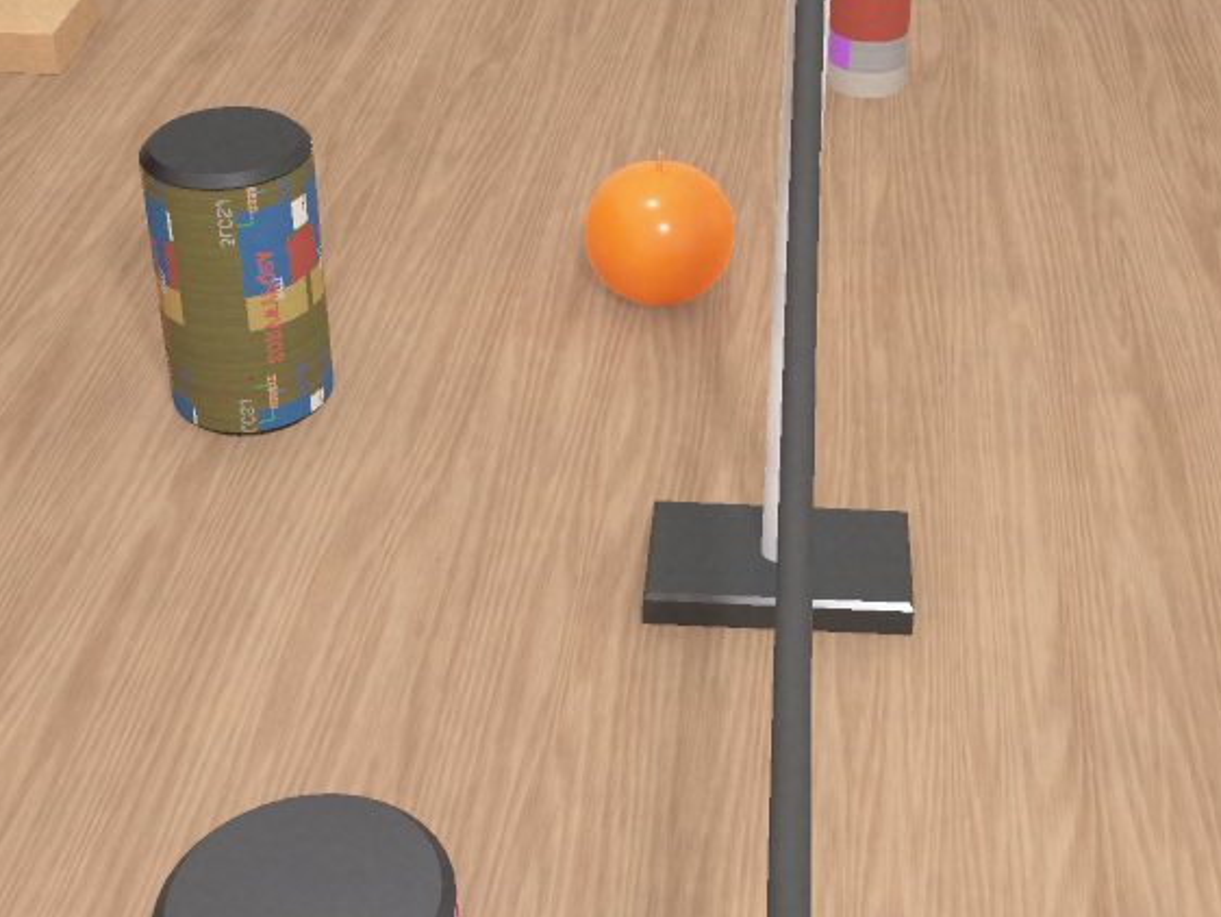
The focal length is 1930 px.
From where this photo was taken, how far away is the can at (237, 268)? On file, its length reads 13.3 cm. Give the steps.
Real size ~ 13.3 cm, as given
Endpoints: (220, 107), (260, 432)
Apparent size = sqrt((260 - 220)**2 + (432 - 107)**2) = 327 px
Depth = focal length * real size / apparent size = 1930 * 13.3 / 327 = 78.5 cm
